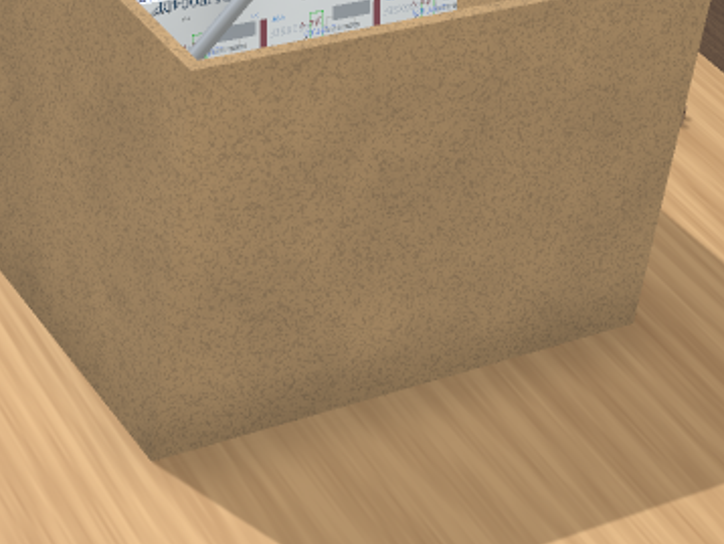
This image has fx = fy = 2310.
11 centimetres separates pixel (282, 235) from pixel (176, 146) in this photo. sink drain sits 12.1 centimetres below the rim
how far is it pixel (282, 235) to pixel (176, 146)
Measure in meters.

0.11 m

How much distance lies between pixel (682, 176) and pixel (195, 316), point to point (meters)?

0.564 m

